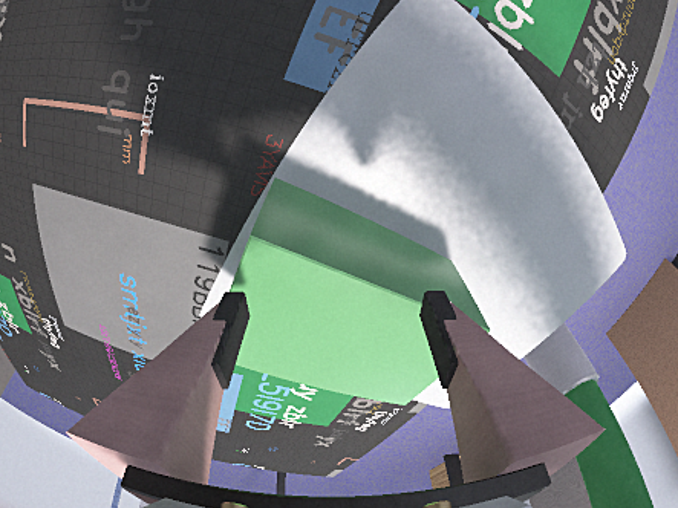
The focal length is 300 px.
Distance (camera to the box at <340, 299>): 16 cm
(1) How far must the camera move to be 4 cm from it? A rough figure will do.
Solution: Going by the figure you gave, it's 12 cm.
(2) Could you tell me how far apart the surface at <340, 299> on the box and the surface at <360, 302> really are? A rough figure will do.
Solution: It comes to 1 cm.
